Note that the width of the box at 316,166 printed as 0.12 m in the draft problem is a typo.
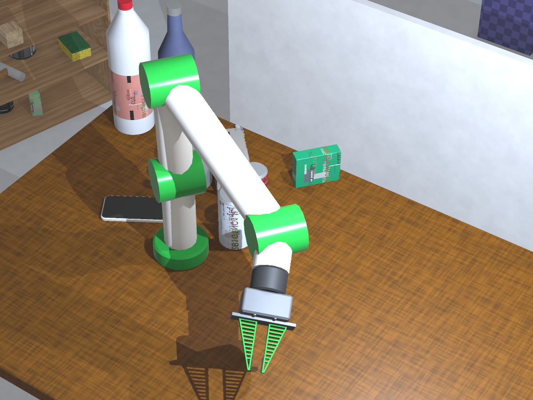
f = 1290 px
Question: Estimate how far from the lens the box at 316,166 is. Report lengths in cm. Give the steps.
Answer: Actual size ~ 10.1 cm
Opposite edges: (292, 170), (340, 161)
Size in the image = sqrt((340 - 292)**2 + (170 - 161)**2) = 49 px
Depth = focal length * actual size / size in the image = 1290 * 10.1 / 49 = 265.9 cm
